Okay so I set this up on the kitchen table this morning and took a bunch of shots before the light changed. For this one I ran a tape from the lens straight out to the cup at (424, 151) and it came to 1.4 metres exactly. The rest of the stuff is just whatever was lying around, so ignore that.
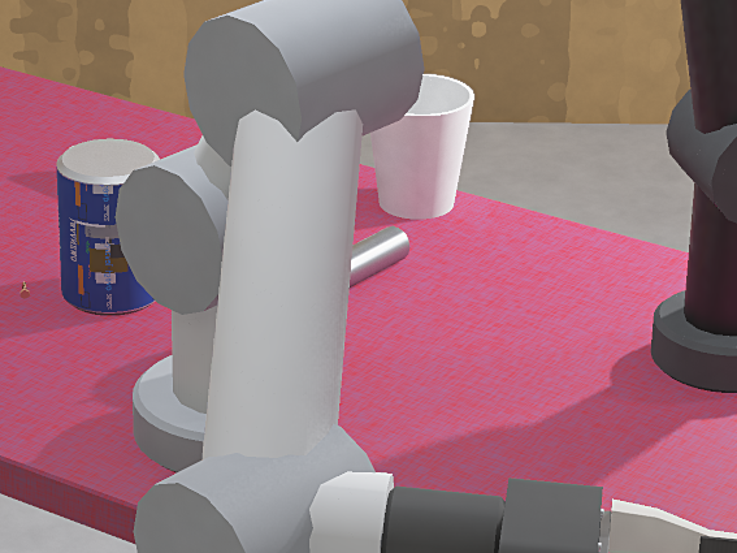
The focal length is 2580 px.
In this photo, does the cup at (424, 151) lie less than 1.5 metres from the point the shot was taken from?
Yes.
